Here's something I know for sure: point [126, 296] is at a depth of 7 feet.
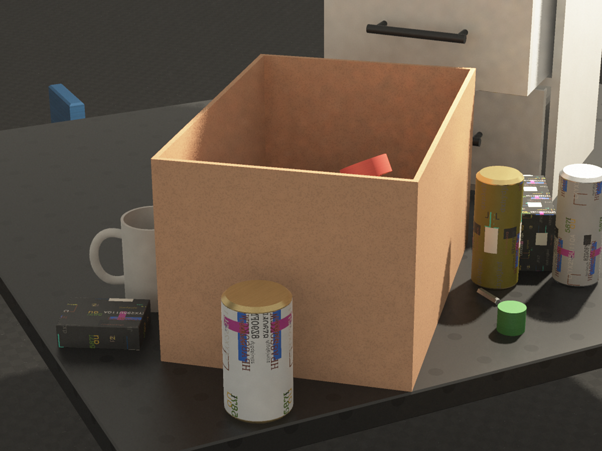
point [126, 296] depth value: 7 feet.
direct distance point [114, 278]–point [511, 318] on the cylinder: 2 feet.
